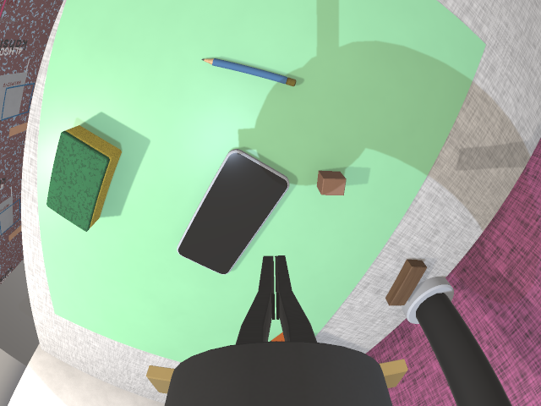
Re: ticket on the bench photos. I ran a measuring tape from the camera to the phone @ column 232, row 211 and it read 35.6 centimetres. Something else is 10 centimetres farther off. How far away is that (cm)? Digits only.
45.6
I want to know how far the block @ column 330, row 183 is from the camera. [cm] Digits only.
32.3
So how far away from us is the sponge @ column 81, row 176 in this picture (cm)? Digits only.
28.8
